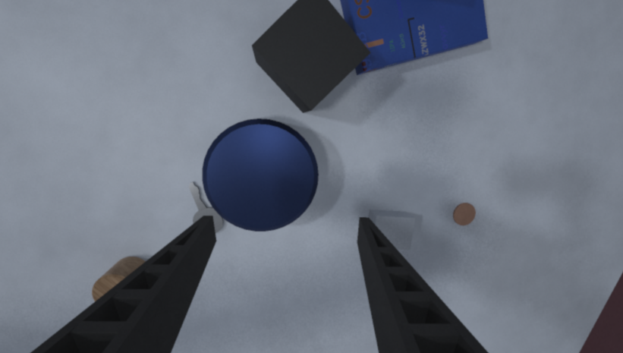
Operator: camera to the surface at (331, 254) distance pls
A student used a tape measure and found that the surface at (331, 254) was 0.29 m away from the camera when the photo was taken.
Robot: 0.29 m
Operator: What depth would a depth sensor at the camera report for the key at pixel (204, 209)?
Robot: approximately 0.261 m
